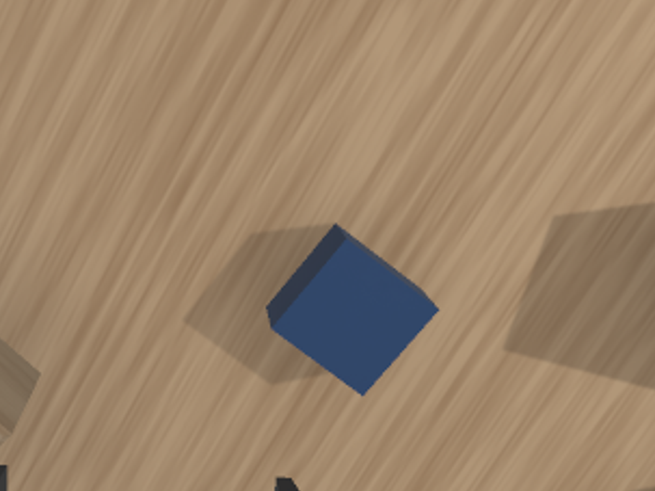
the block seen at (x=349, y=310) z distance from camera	8.1 inches
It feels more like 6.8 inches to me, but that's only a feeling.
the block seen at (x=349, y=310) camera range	8.1 inches
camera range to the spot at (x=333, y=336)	8.1 inches
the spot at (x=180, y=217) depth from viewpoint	8.2 inches
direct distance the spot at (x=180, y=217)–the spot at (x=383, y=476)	3.8 inches
